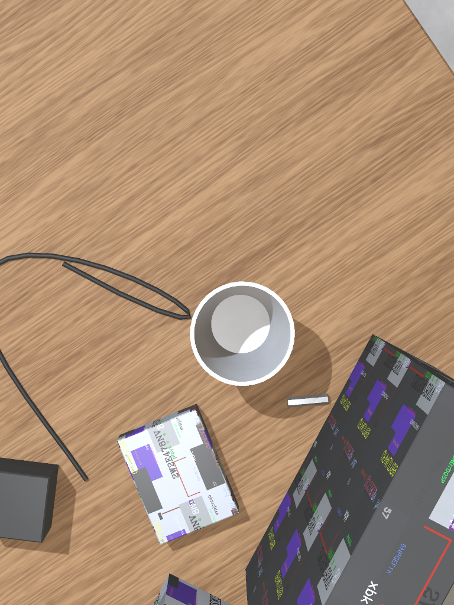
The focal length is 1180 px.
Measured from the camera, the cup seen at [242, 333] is 95.5 centimetres away.
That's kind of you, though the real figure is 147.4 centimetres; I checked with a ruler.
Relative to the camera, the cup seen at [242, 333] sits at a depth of 147.4 centimetres.
